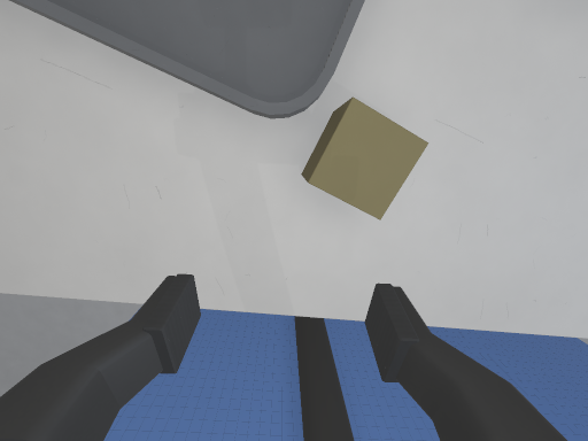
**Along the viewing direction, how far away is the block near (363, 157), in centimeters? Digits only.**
15.6

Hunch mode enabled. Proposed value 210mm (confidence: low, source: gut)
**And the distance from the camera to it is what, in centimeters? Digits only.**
15.6

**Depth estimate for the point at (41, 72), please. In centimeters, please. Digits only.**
18.4

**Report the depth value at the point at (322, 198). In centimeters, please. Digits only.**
22.2

